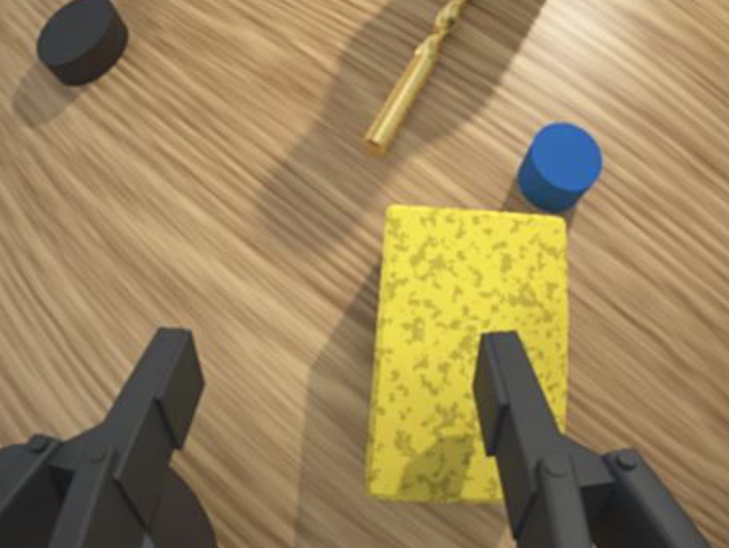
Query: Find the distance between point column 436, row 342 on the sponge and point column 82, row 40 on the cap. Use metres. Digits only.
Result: 0.22
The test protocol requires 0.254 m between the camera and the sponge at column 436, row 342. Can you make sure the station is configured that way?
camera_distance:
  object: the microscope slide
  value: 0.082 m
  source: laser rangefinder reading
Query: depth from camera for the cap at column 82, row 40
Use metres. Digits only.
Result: 0.207
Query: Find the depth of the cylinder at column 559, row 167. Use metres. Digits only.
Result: 0.175
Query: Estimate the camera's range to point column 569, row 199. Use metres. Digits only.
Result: 0.181
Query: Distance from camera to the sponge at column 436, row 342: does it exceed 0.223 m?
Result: no
